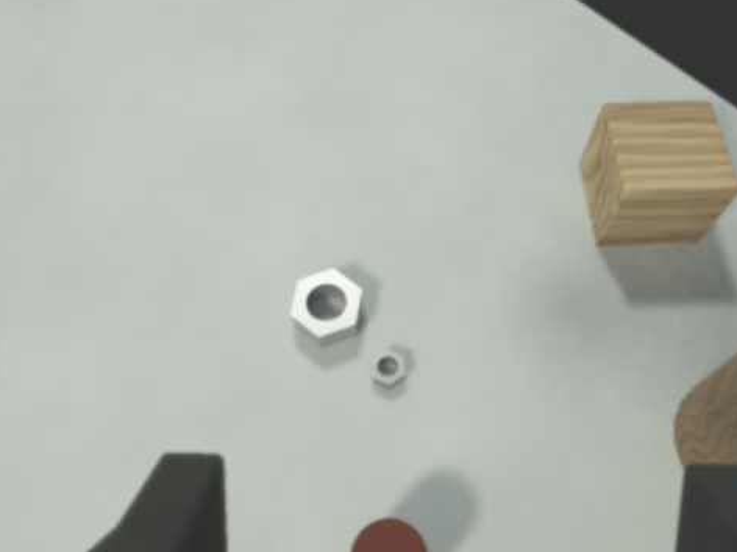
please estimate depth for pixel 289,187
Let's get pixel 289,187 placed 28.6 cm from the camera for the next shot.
31.7 cm
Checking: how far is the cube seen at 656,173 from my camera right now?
26.4 cm
